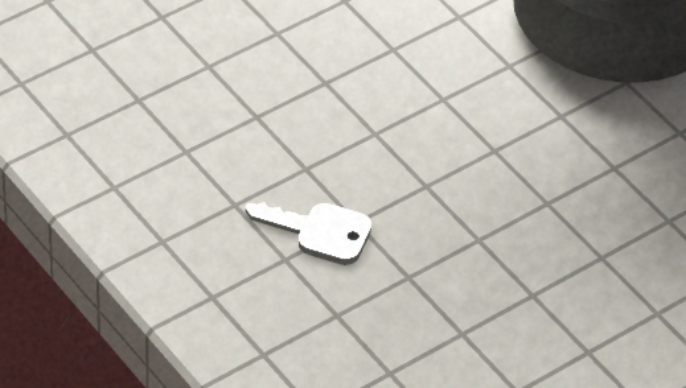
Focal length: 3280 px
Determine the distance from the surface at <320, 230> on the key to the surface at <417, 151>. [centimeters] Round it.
Close to 5 cm.
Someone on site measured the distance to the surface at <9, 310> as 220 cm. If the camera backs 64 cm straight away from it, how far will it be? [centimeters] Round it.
That would be 284 cm.
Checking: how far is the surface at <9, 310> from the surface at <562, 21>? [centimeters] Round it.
I get 116 cm.
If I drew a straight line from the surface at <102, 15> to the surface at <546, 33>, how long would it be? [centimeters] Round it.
15 cm
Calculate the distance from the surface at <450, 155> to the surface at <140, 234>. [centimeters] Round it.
I get 11 cm.
